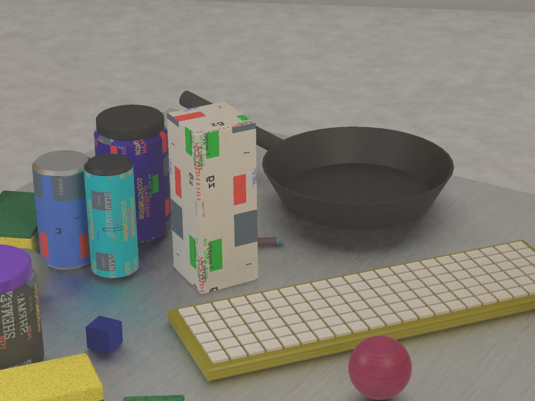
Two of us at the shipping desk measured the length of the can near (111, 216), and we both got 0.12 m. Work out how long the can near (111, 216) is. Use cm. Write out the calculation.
Actual size = 12.0 cm, as given
There's nothing to calculate: the length is 12.0 cm.
